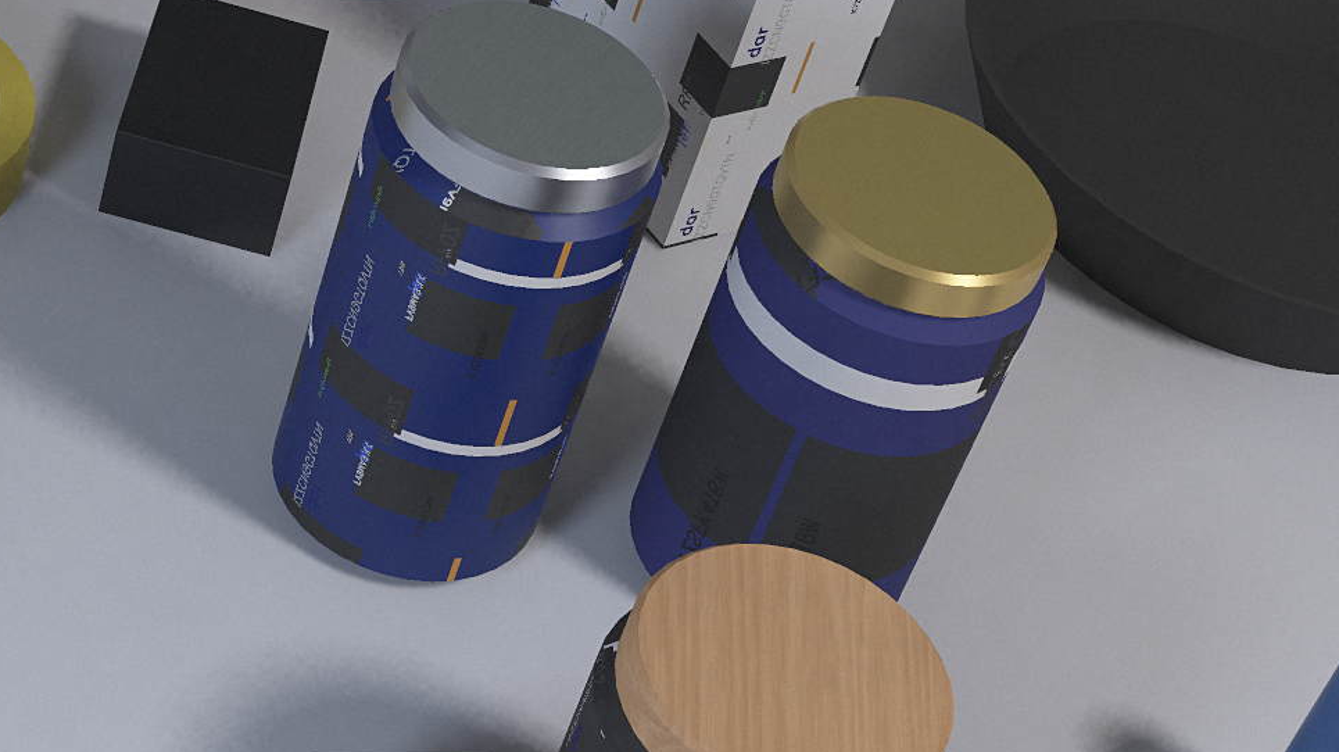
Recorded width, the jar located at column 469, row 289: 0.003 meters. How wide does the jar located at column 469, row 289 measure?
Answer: That 0.003 meters doesn't fit this picture. I'd estimate 0.076 meters.
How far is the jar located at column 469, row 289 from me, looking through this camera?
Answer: 0.83 meters
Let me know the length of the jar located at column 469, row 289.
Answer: 0.164 meters
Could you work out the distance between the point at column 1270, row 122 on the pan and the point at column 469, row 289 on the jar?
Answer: 0.465 meters
